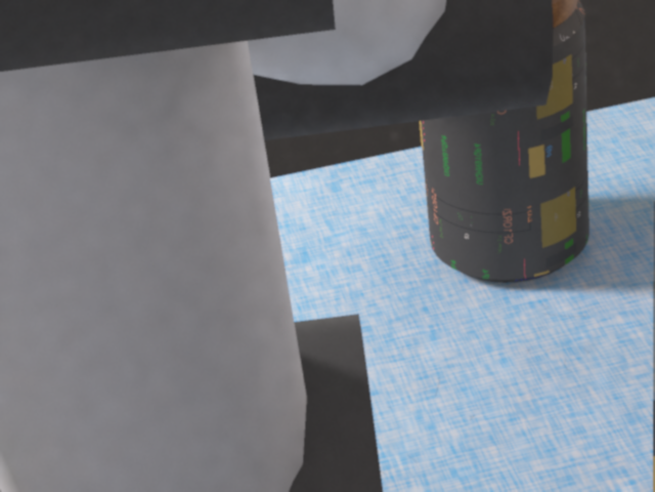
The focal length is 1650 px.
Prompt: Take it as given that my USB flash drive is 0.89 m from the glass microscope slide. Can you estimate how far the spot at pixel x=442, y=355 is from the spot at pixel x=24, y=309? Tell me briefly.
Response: Looks like 0.461 m.

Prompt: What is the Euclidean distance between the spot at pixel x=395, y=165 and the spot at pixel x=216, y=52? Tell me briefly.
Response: Somewhere around 0.608 m.

